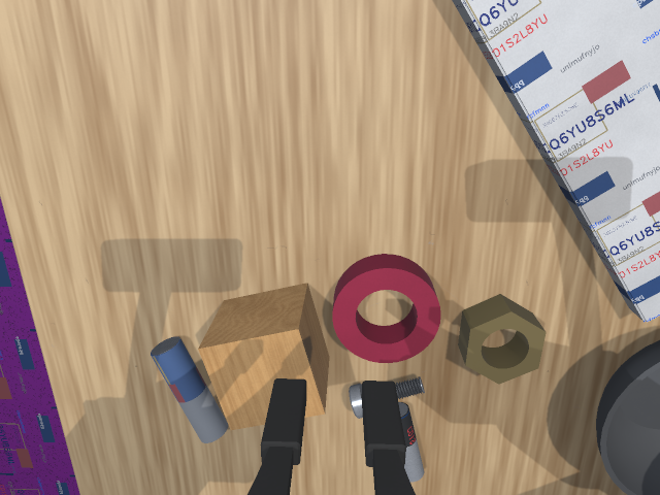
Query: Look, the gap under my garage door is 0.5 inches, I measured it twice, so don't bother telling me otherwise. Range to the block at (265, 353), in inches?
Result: 9
